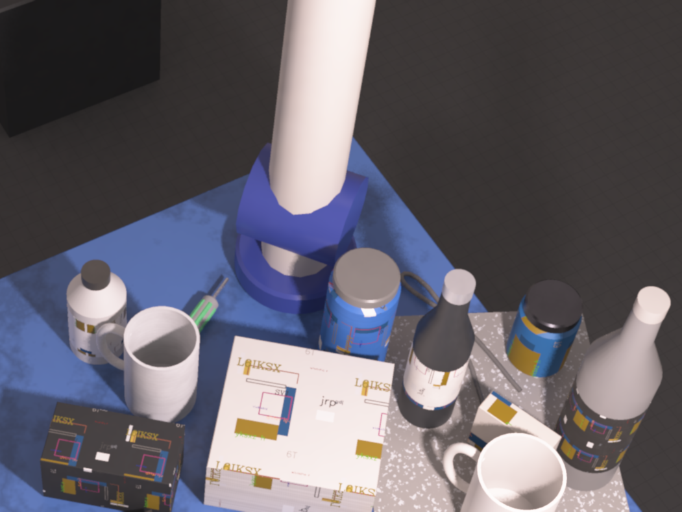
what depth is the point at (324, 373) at About 1.66 meters from the camera.
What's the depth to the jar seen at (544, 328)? 1.71 meters, roughly.
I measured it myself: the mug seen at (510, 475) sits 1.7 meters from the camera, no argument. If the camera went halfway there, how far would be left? That would be 0.85 meters.
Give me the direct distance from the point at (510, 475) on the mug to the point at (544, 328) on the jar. It comes to 0.16 meters.
